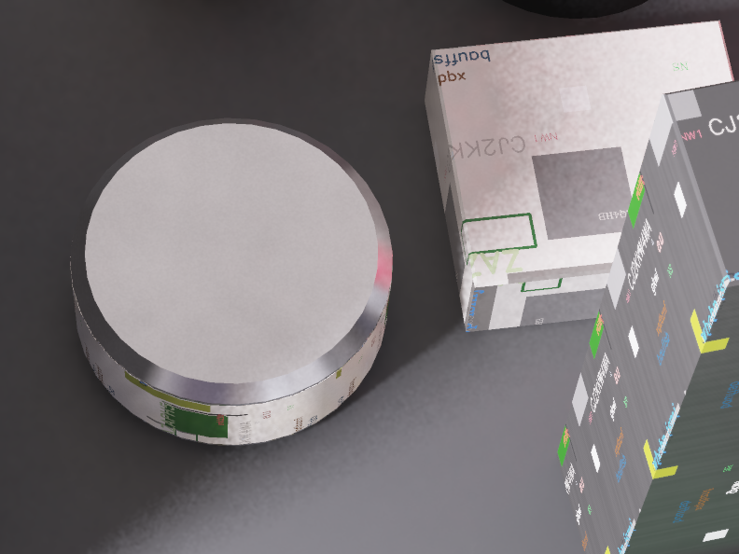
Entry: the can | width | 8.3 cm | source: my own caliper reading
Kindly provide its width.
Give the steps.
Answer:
Physical size = 8.3 cm (as stated)
So the width is 8.3 cm.
